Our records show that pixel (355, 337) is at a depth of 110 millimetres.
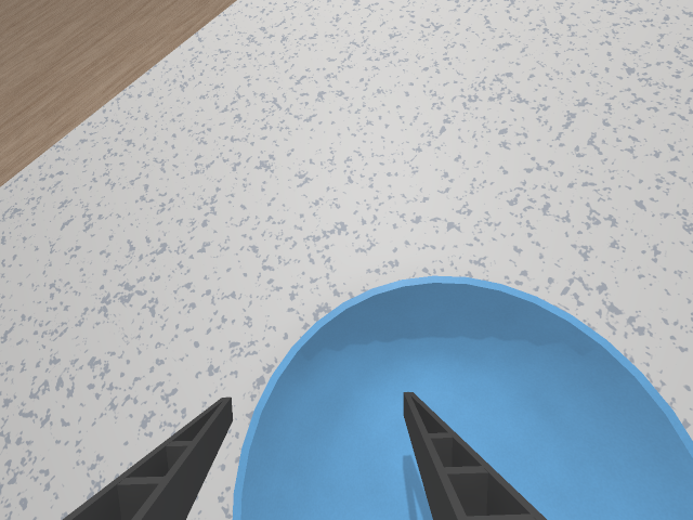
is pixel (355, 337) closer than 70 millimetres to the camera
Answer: No.
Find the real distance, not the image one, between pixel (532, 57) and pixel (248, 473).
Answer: About 240 millimetres.
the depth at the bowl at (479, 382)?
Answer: About 113 millimetres.
